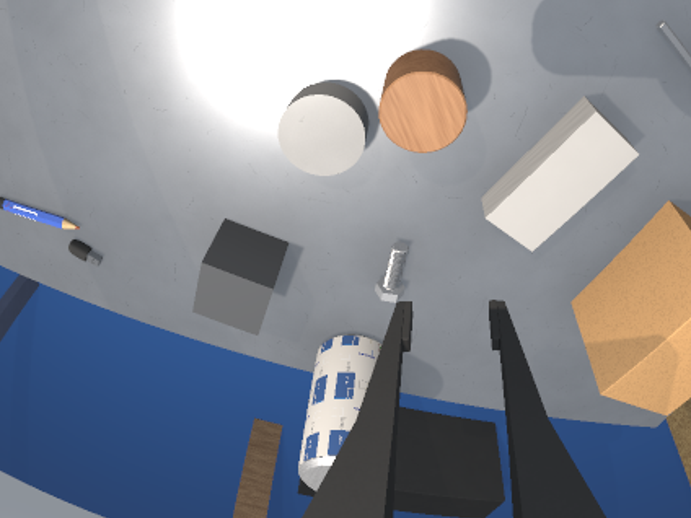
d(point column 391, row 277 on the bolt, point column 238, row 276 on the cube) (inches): 4
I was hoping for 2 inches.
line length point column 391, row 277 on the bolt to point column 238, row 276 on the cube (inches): 4
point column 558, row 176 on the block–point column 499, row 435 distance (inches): 85
